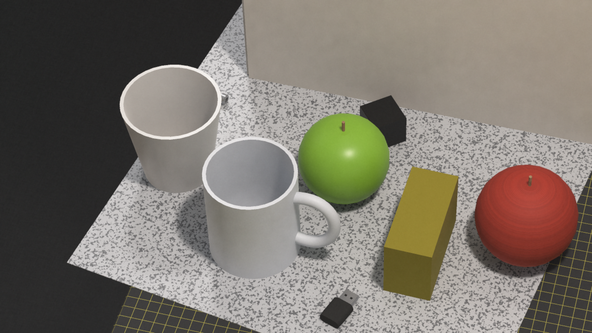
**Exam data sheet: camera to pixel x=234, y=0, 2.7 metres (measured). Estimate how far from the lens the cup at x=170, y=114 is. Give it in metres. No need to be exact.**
1.5 metres from the camera.

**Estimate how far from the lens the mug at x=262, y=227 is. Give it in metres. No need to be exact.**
The depth is 1.4 metres.

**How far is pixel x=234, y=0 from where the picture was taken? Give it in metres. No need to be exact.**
The camera is 2.7 metres from pixel x=234, y=0.

